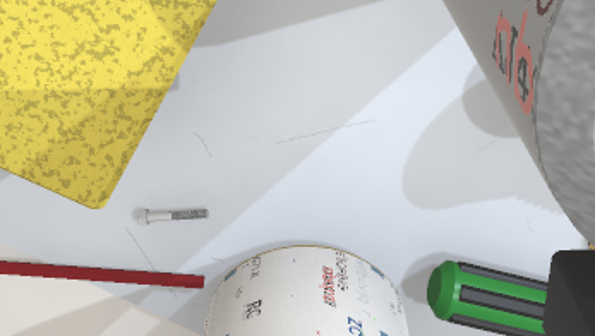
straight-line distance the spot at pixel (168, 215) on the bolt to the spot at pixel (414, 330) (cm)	9.3
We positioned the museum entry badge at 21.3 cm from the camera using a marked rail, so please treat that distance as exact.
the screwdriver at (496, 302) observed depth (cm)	23.1
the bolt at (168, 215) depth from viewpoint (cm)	23.2
